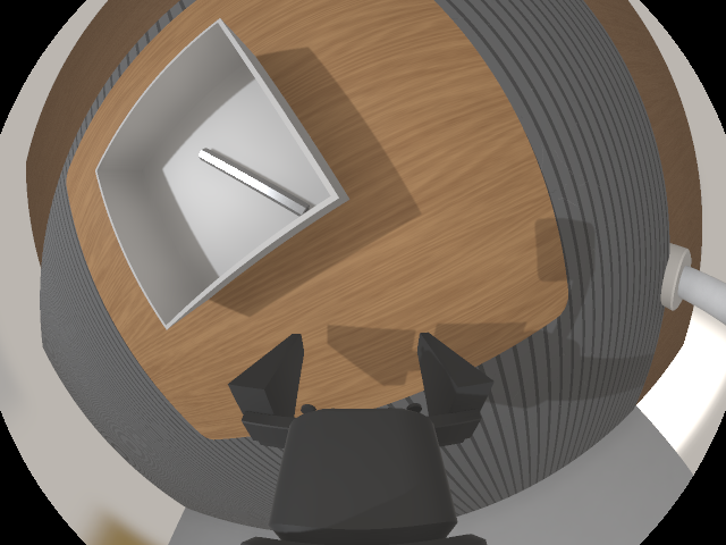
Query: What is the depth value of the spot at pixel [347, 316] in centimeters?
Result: roughly 14.8 centimeters
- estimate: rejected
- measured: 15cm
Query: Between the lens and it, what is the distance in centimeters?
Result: 15 centimeters
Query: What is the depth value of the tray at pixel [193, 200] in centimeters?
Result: roughly 12.7 centimeters
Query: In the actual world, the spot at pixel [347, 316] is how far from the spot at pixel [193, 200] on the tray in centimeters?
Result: roughly 12.9 centimeters
